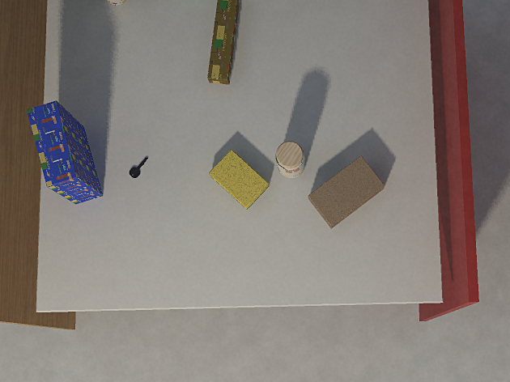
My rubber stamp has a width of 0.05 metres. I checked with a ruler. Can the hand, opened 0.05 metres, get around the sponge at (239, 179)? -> No
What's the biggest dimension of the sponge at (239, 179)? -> 0.12 metres
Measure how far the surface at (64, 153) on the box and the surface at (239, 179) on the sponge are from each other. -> 0.38 metres
